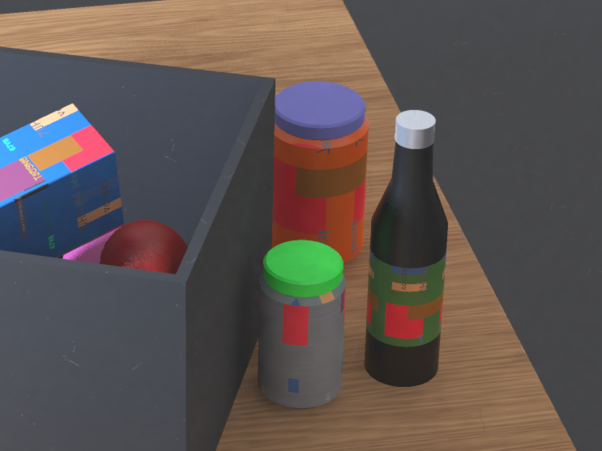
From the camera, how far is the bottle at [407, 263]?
1.77 m

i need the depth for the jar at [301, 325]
1.76 m

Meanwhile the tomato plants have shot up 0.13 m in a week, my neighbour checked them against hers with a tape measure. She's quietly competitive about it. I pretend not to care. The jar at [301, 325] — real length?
0.13 m

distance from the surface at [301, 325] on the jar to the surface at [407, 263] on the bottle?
0.1 m

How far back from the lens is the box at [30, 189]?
1.65 m

